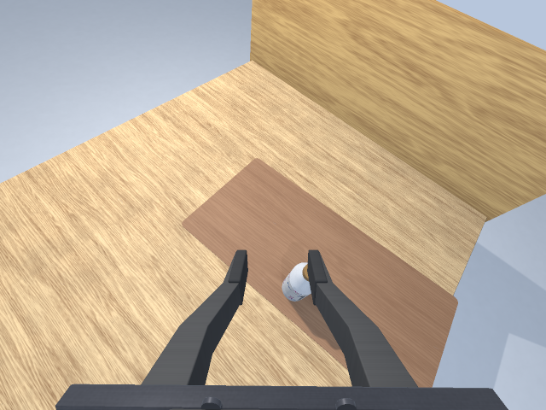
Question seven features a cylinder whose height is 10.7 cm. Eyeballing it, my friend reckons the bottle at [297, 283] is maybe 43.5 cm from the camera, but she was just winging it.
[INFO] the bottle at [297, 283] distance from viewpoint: 42.3 cm
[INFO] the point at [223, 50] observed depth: 227 cm
